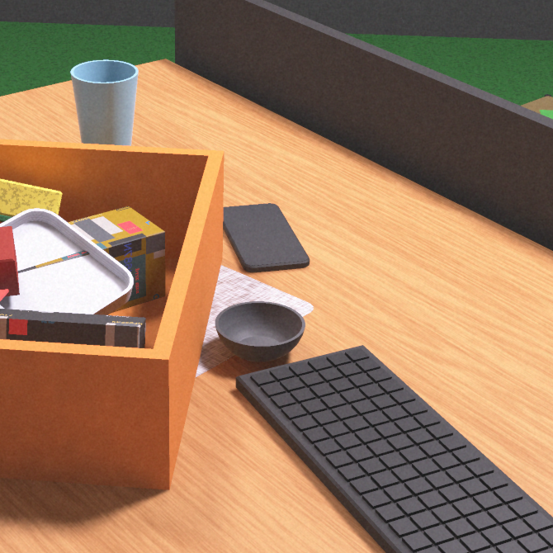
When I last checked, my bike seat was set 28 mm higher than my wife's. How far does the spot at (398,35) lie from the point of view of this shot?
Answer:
~4949 mm
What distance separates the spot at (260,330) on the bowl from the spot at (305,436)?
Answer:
~187 mm
